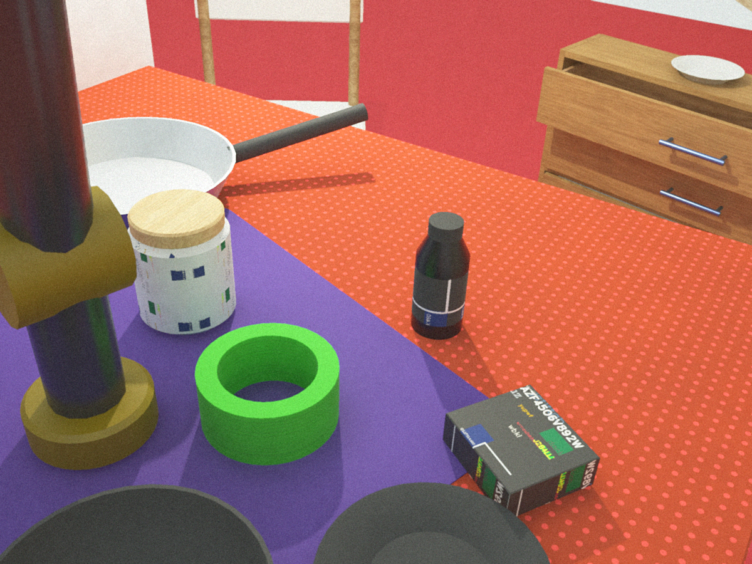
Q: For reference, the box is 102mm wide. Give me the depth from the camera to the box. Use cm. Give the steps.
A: Physical size = 10.2 cm (your figure)
Edges: (475, 482), (560, 417)
Size in pixels = √((560 - 475)² + (482 - 417)²) = 107 px
Focal length ≈ 780 px
Distance from the camera = focal length × physical size / size in pixels = 780 × 10.2 / 107 = 74.4 cm
